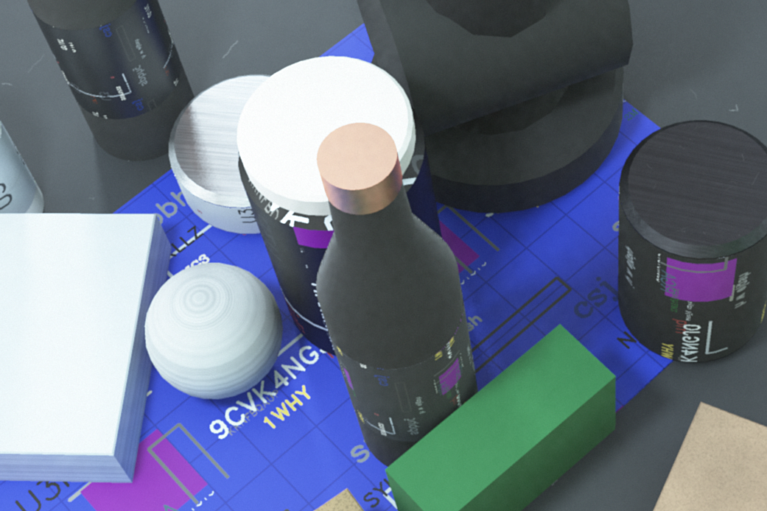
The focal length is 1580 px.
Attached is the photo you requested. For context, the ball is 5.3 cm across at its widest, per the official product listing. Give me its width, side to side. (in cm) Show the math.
True size = 5.3 cm, as given
No estimate is needed, so the answer is 5.3 cm.
